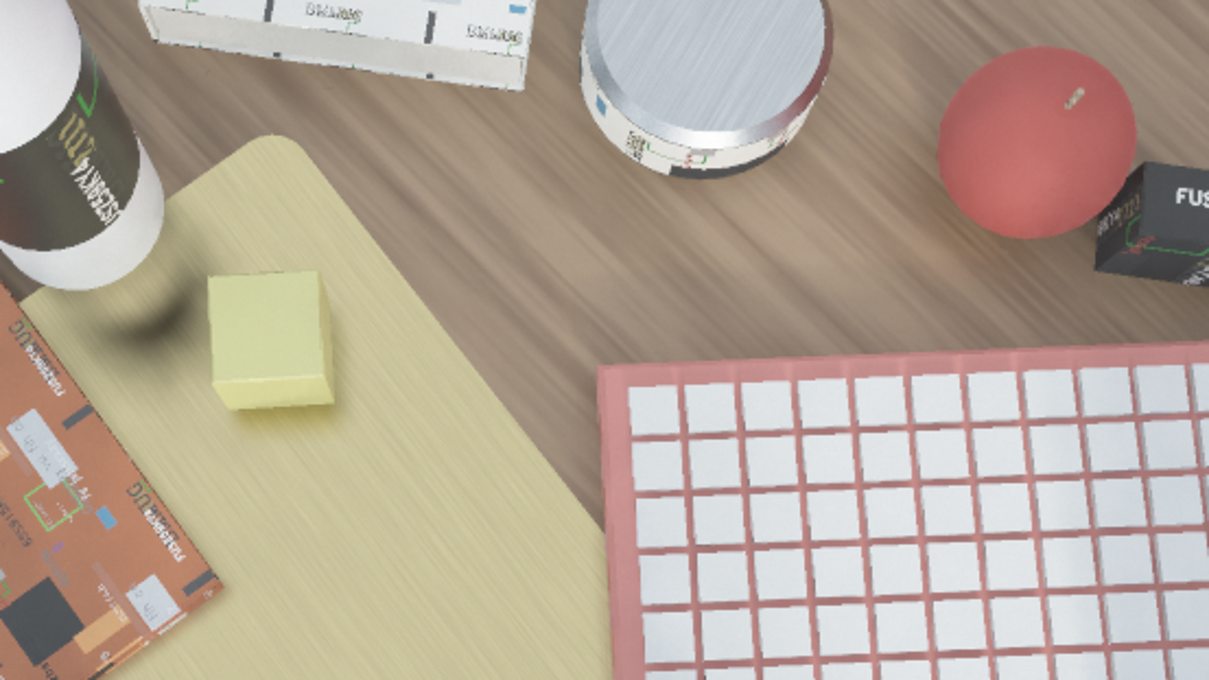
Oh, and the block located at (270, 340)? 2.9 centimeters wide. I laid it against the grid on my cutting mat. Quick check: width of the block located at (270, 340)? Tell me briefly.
Using the given value, 2.9 centimeters.

